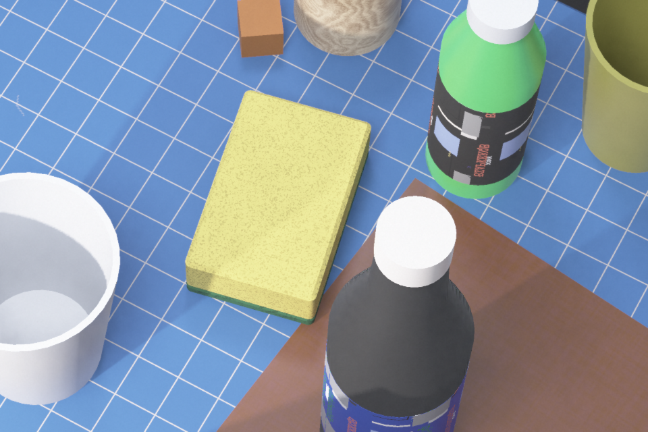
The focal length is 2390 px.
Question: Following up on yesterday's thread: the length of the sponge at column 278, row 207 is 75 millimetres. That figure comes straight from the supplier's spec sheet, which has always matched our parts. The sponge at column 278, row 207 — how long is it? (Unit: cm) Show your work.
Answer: Physical span ≈ 7.5 cm, as given
Answer: 7.5 cm
